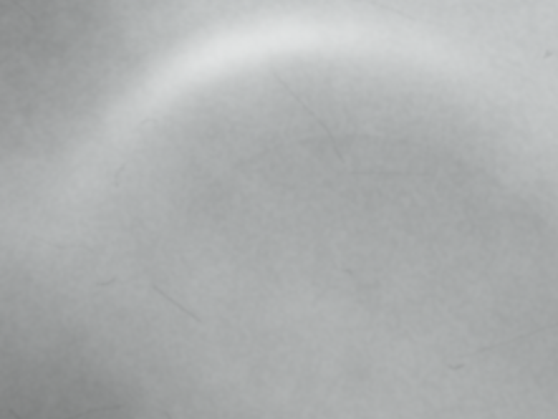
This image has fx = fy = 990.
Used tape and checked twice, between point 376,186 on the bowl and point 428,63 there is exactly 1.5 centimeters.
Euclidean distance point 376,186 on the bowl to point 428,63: 1.5 centimeters.
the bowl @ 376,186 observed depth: 10.8 centimeters.
